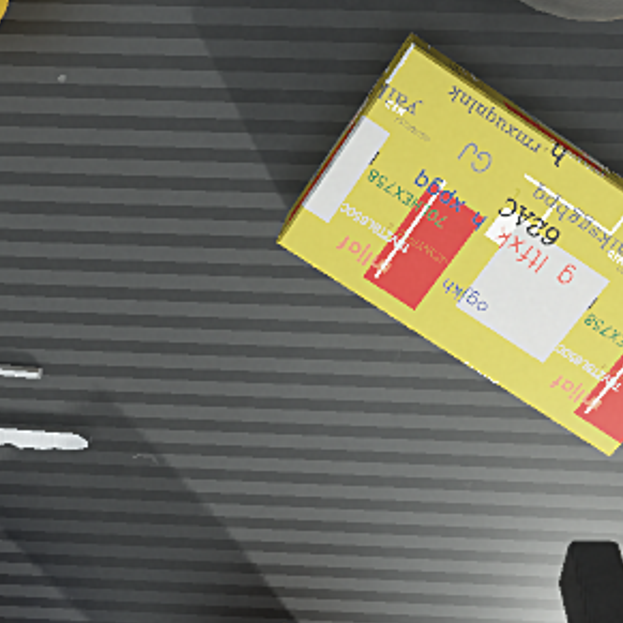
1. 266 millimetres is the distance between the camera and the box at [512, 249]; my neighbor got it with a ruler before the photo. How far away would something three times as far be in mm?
798 millimetres.
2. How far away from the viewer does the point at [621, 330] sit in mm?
273 millimetres.
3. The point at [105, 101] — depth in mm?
292 millimetres.
